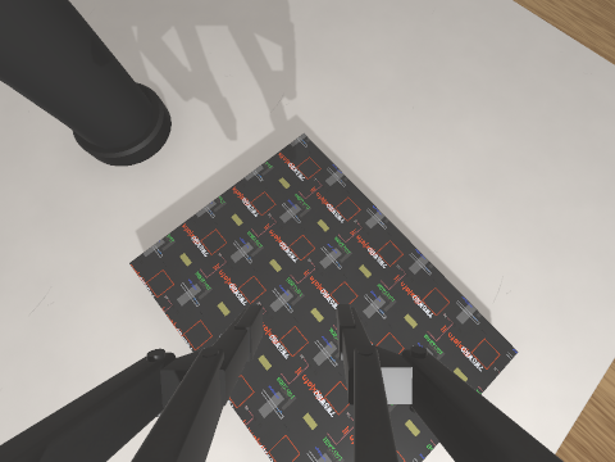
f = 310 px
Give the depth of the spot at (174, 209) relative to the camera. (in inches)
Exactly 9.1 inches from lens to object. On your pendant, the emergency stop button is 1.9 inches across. 9.1 inches
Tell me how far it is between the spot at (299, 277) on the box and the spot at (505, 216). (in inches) 6.3 inches
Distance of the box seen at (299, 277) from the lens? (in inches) 7.4 inches
